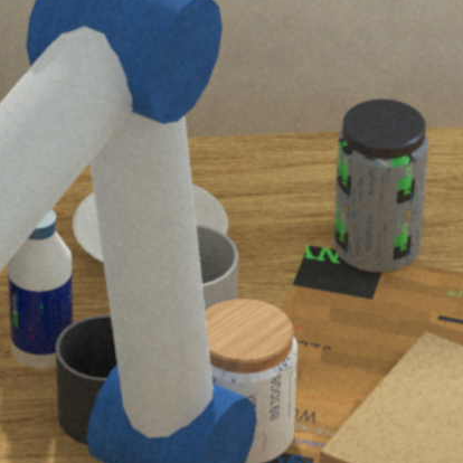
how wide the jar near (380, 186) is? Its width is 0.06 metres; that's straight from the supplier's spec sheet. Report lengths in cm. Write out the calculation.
Physical size = 6.0 cm (as stated)
There's nothing to calculate: the width is 6.0 cm.
